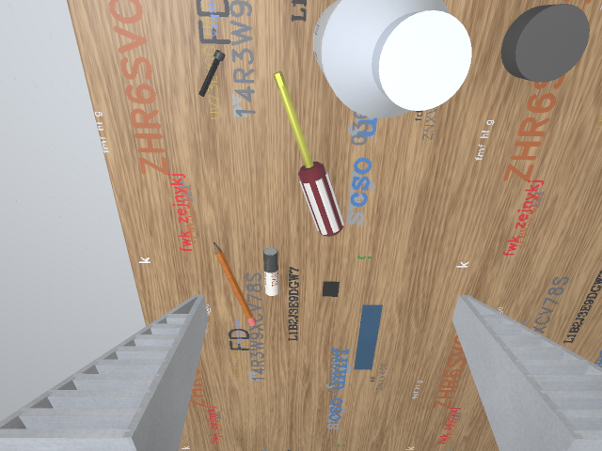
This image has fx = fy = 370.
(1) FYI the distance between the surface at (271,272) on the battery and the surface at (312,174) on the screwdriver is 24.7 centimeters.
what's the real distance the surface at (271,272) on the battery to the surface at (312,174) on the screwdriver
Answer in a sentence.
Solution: From the surface at (271,272) on the battery to the surface at (312,174) on the screwdriver it is 24.7 centimeters.
